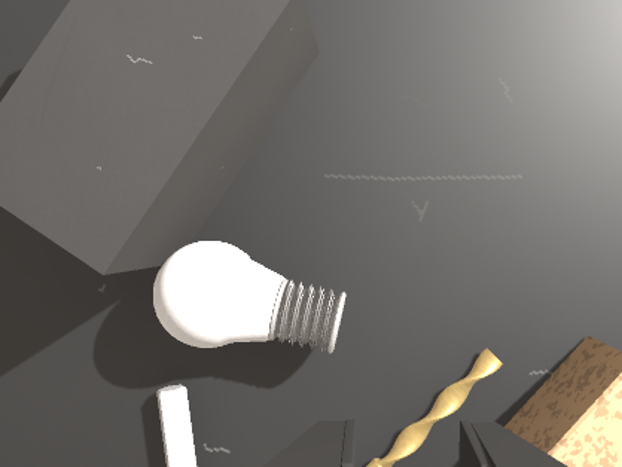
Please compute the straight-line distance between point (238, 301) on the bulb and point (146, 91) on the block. 5.4cm
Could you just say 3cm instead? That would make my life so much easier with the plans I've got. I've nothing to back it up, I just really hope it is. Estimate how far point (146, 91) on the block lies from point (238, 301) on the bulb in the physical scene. 5.4cm
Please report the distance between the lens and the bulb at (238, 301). 15.5cm
